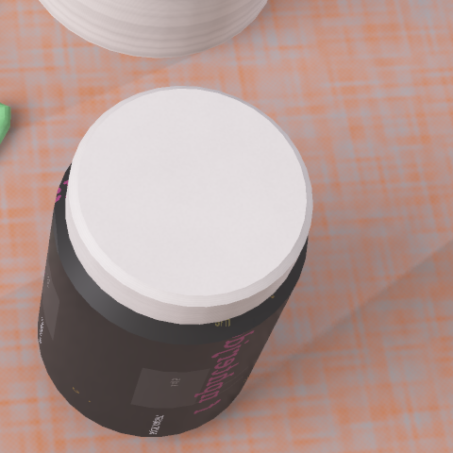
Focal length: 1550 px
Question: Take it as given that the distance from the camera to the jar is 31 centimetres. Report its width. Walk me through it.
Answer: Distance from the camera = 31.0 cm (as stated)
Endpoints: (49, 242), (296, 281)
Size in pixels = √((296 − 49)² + (281 − 242)²) = 250 px
True size = distance from the camera × size in pixels ÷ focal length = 31.0 × 250 ÷ 1550 = 5.0 cm
